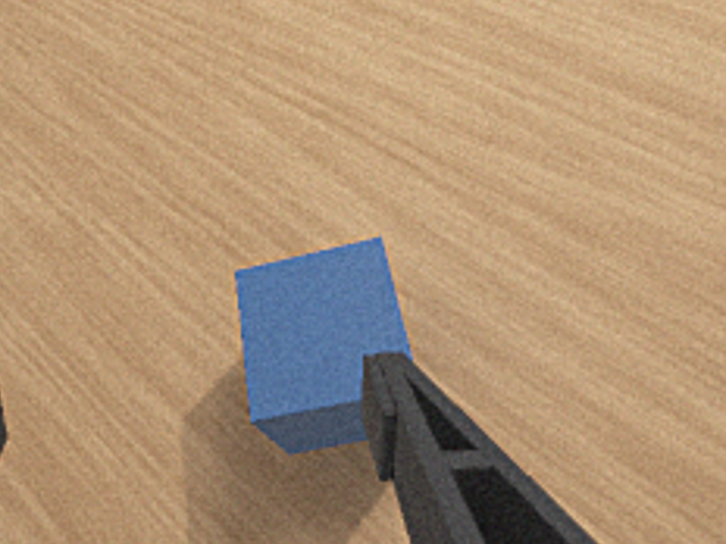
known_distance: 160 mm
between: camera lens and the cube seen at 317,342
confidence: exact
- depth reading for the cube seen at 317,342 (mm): 160
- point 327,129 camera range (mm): 235
